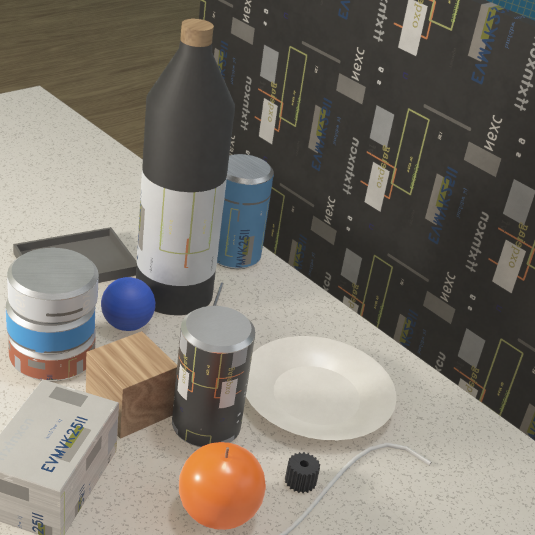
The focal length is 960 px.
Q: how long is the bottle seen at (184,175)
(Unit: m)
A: 0.315
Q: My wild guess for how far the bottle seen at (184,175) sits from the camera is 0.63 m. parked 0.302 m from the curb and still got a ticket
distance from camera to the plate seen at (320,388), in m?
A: 0.972
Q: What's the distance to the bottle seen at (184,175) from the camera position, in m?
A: 0.945
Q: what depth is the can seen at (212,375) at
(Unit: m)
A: 0.832
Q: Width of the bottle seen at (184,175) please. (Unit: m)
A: 0.086
